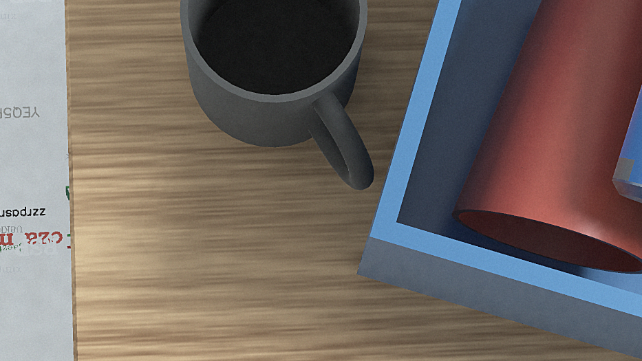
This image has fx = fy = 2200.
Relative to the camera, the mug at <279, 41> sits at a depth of 95.2 centimeters.
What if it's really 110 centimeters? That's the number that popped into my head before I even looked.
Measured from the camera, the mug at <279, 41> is 95.2 centimeters away.
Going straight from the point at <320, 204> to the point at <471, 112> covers 7.7 centimeters.
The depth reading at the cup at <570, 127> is 87 centimeters.
